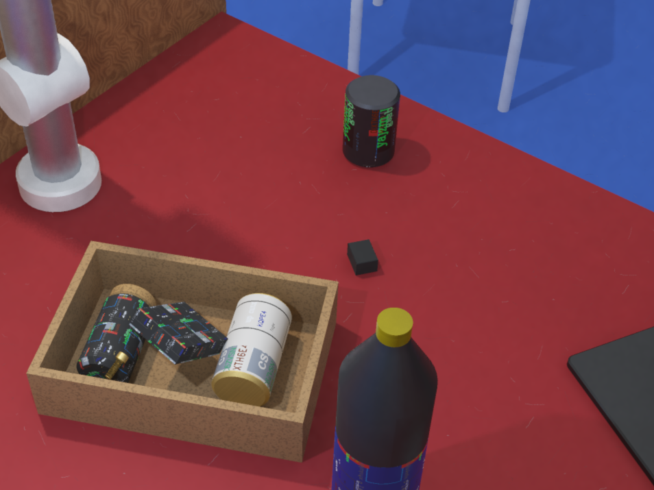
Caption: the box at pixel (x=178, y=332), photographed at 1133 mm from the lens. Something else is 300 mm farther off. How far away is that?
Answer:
1433 mm
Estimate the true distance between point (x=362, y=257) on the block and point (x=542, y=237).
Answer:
249 mm
